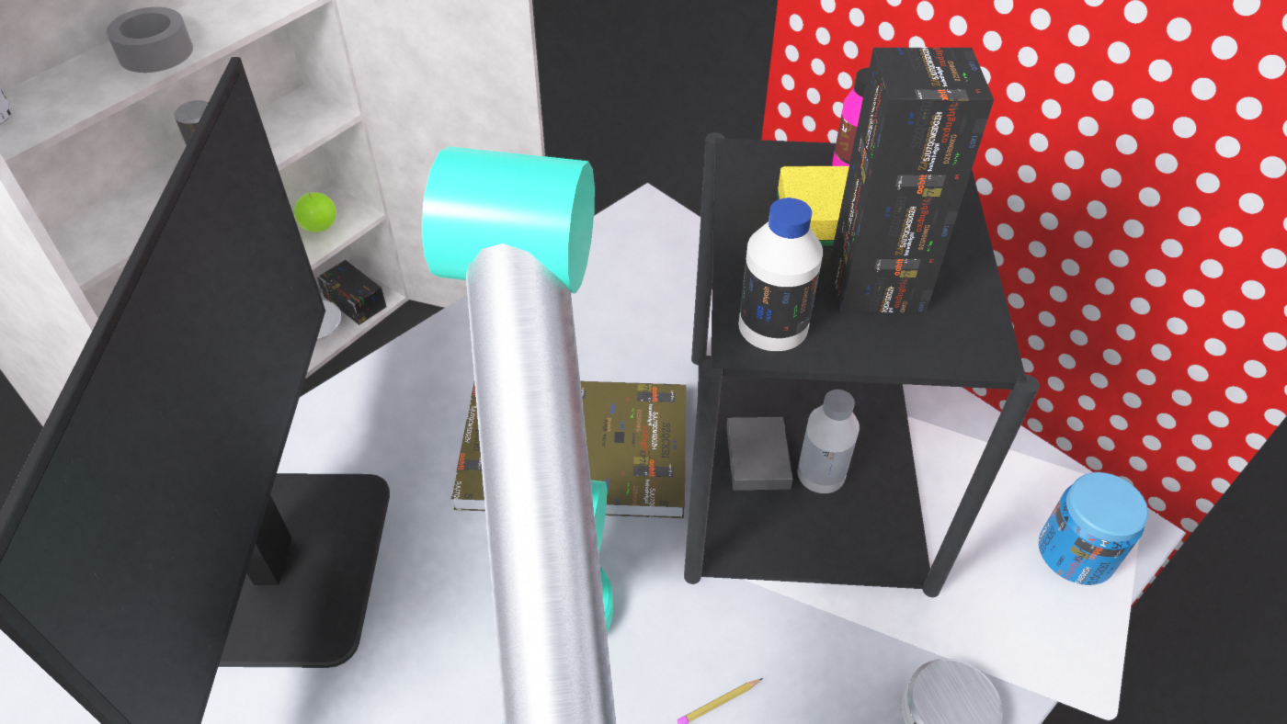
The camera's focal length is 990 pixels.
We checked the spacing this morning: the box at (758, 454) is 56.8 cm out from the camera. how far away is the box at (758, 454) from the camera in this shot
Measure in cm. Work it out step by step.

Depth = 56.8 cm (as stated)
So the depth is 56.8 cm.
